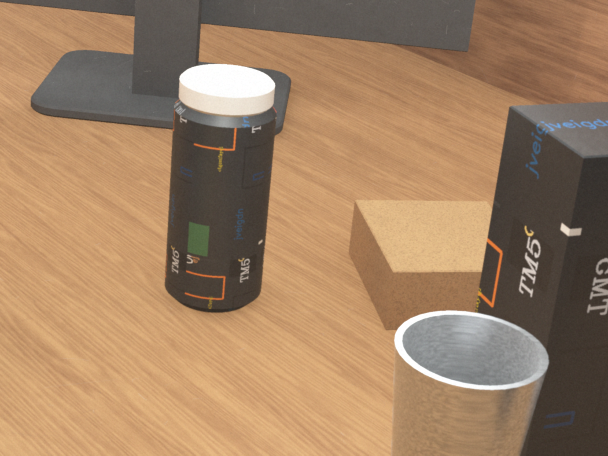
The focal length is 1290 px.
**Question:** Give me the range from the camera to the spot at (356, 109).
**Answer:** 119.7 centimetres

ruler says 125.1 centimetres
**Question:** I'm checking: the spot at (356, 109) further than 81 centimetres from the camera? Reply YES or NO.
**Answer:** YES

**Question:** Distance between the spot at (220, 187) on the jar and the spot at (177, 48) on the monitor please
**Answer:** 40.2 centimetres

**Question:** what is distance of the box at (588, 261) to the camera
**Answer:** 63.4 centimetres

